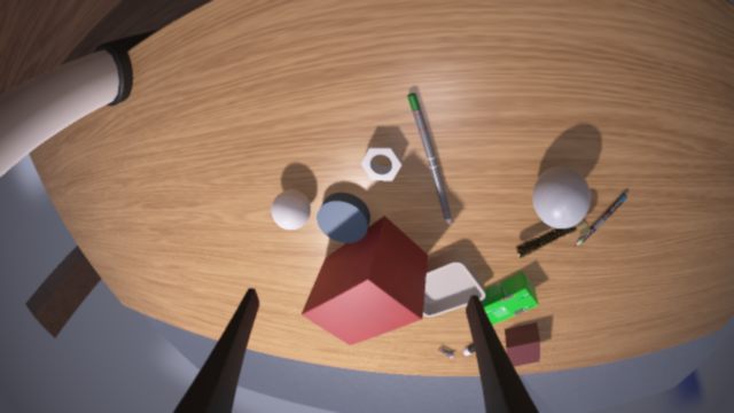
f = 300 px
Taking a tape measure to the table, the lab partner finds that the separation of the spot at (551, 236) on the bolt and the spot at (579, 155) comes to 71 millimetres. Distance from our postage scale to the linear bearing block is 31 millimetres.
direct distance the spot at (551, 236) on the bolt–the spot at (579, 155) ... 71 millimetres.
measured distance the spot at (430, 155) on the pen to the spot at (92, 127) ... 429 millimetres.
